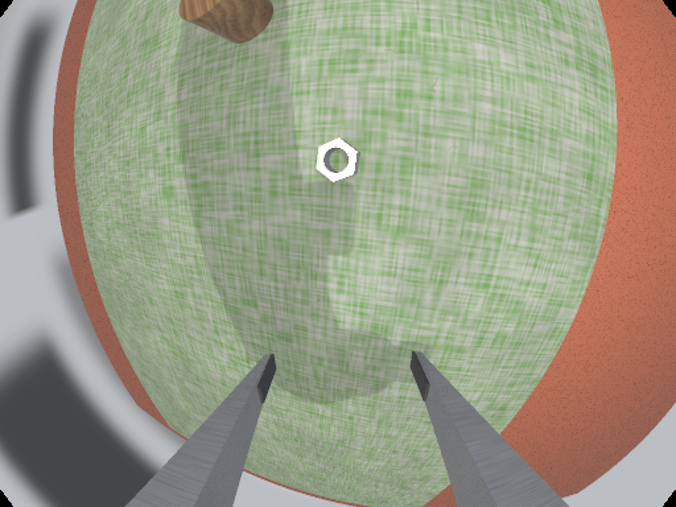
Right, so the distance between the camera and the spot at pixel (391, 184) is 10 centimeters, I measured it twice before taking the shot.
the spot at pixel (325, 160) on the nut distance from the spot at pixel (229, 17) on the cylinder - 8 centimeters
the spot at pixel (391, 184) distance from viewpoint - 10 centimeters
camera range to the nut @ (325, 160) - 10 centimeters
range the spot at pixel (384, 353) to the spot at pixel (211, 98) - 16 centimeters
